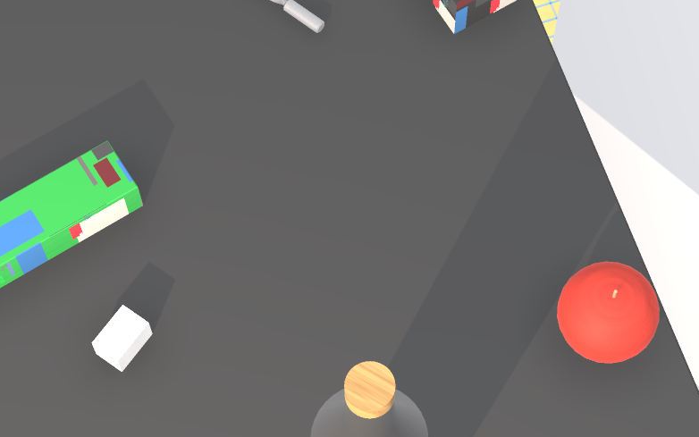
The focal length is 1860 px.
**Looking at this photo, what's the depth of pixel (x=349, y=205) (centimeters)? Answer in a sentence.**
In camera coordinates, pixel (x=349, y=205) has a depth of 146cm.

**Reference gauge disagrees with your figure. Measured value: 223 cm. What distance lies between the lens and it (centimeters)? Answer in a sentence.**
The distance from the camera to pixel (x=349, y=205) is 223cm.

